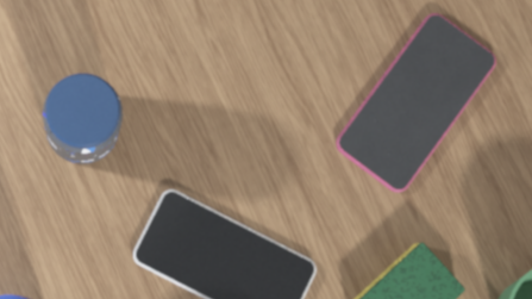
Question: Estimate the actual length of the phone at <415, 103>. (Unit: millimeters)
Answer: approx. 157mm

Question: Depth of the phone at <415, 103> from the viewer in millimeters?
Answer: approx. 1196mm

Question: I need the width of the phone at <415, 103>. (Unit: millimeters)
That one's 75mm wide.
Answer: 75mm

